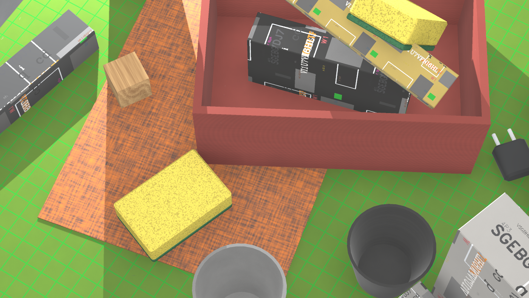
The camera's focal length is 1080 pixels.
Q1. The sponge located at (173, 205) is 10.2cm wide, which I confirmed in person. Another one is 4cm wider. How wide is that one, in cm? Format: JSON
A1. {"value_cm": 14.2}

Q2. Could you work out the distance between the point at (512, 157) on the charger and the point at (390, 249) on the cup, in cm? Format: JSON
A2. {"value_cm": 23.1}

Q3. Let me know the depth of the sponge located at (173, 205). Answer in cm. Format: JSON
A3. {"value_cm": 154.8}

